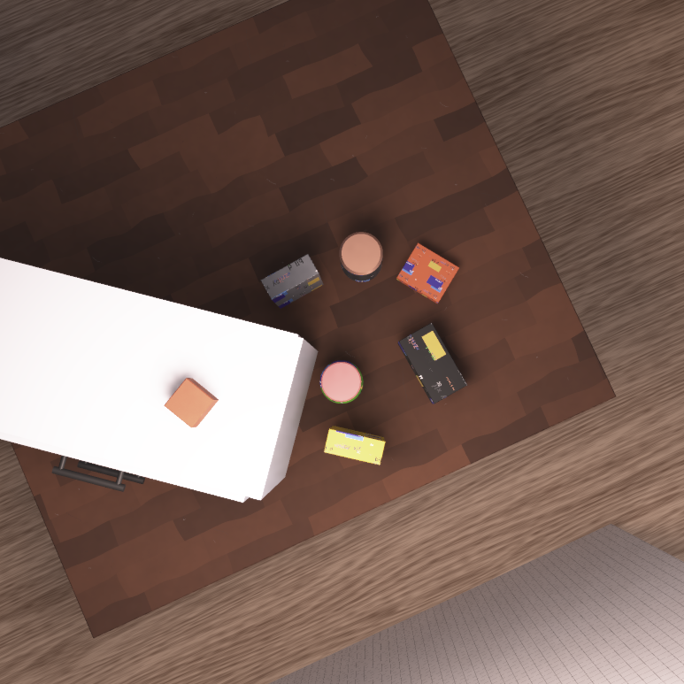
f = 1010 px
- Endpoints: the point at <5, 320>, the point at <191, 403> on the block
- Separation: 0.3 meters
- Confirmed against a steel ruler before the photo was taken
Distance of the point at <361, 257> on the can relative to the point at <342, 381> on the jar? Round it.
0.2 meters

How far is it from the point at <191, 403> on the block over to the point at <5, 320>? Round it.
Using the given value, 0.3 meters.

